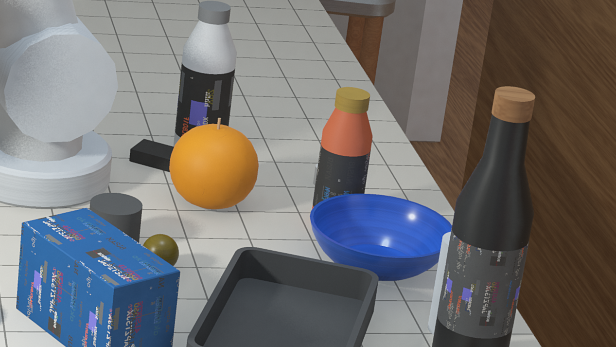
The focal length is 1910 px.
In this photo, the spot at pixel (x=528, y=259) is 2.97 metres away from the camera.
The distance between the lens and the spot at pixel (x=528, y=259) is 2.97 metres.
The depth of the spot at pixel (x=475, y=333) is 1.85 metres.
